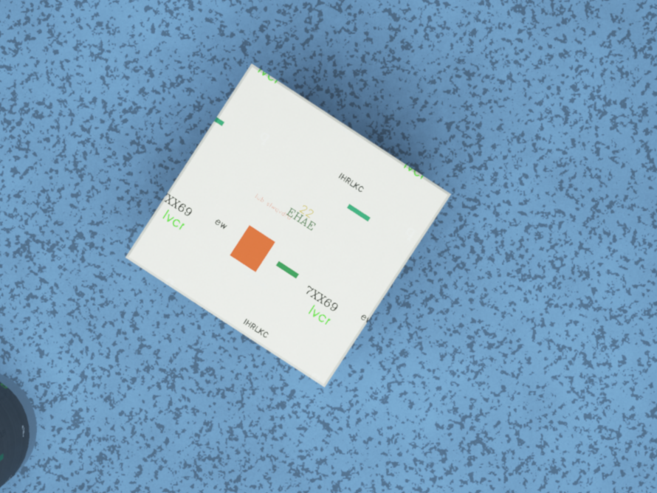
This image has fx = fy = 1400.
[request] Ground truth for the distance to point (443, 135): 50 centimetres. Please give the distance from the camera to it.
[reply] 50 centimetres
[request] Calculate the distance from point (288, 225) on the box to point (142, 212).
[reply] 12.3 centimetres
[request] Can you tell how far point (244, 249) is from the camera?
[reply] 38.9 centimetres
